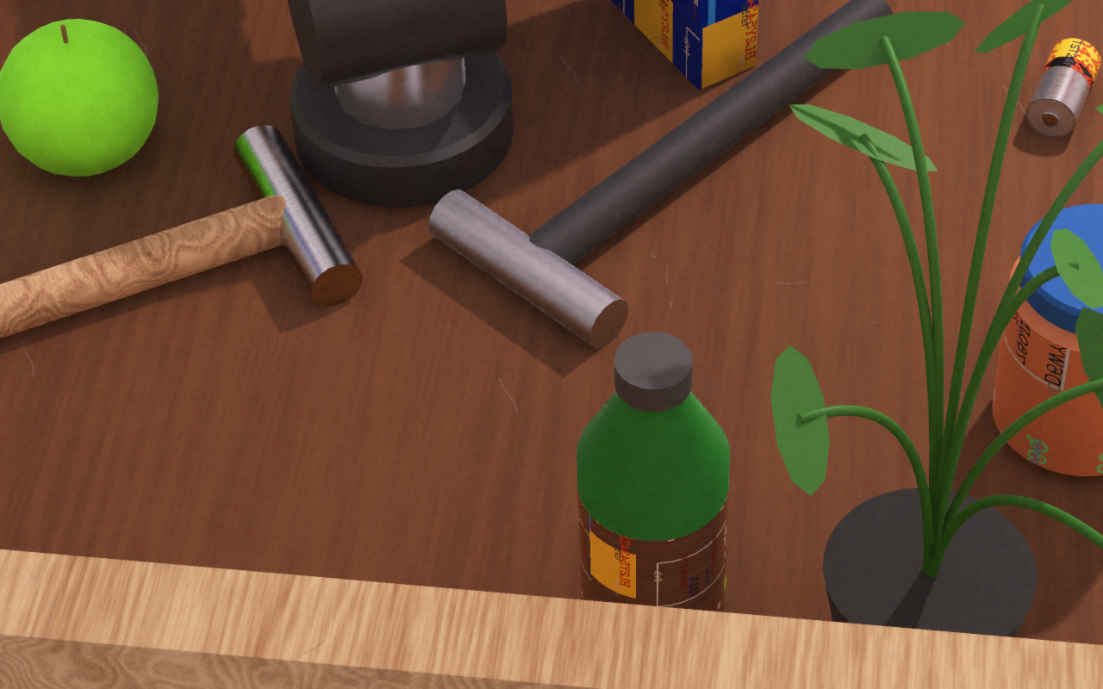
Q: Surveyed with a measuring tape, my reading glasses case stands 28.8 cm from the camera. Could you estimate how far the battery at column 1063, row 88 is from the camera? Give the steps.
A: Physical size: about 5.5 cm
Edge pixels: (1043, 134), (1083, 40)
Size in pixels = sqrt((1083 - 1043)^2 + (134 - 40)^2) = 102 px
Focal length: about 2670 px
Distance = focal length * physical size / size in pixels = 2670 * 5.5 / 102 = 144.0 cm
